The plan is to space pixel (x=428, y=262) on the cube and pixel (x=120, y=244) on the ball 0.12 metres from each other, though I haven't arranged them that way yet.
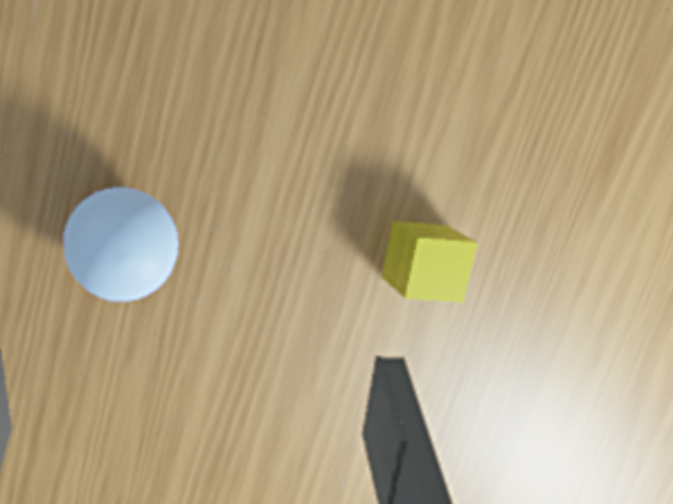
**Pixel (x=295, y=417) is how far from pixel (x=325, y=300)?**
about 0.054 metres

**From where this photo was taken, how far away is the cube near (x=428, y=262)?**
about 0.315 metres

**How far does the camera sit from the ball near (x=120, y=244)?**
about 0.258 metres

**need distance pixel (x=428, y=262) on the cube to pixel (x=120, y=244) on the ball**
about 0.118 metres

